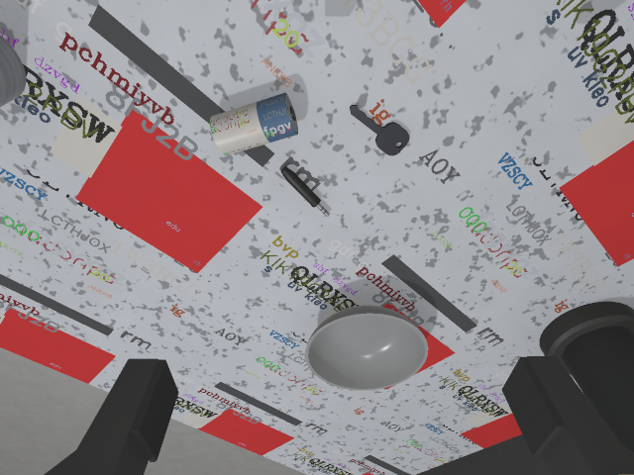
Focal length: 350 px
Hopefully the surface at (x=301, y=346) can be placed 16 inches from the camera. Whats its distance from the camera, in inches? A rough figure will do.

15 inches.

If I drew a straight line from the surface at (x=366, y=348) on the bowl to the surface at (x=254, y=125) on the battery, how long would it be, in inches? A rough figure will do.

10 inches.

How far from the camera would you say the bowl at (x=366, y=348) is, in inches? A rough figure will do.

14 inches.

